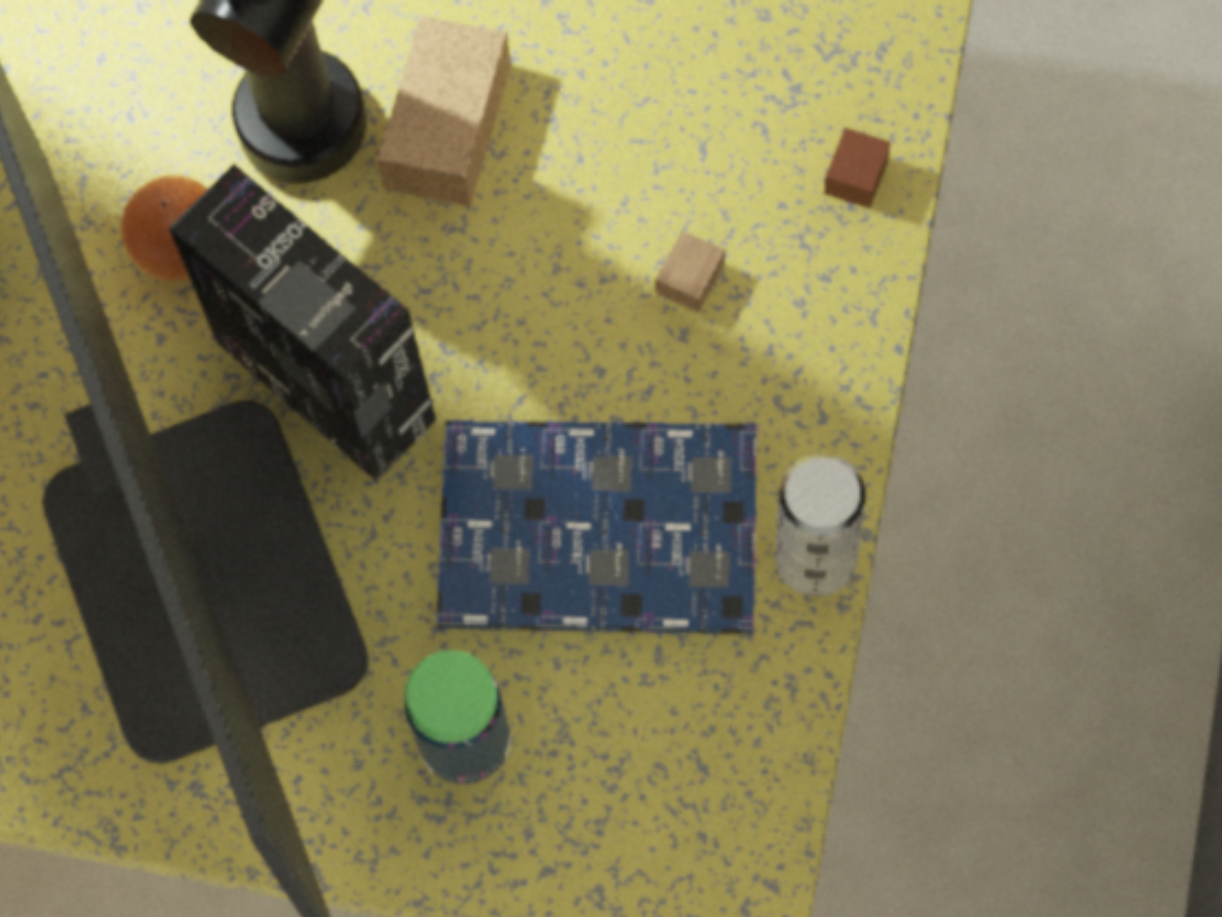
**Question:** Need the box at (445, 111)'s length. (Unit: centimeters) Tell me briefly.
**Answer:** Probably 12 cm.

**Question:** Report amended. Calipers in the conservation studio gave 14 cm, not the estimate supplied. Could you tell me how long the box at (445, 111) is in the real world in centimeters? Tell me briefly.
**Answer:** Based on your figure, 14 cm.

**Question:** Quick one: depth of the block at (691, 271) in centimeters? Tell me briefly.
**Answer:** 234 cm from the camera.

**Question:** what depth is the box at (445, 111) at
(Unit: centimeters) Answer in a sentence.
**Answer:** The camera is 238 cm from the box at (445, 111).

